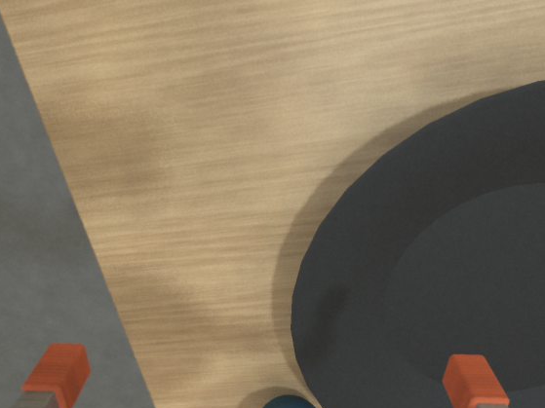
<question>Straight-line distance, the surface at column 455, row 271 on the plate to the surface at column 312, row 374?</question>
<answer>~3.3 inches</answer>
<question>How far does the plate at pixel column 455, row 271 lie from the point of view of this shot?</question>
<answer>~7.2 inches</answer>
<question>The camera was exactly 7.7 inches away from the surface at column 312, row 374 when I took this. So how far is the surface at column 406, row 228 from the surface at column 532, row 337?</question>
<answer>~3.7 inches</answer>
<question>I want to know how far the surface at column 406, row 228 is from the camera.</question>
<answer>~6.8 inches</answer>
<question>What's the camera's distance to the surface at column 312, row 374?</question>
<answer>7.7 inches</answer>
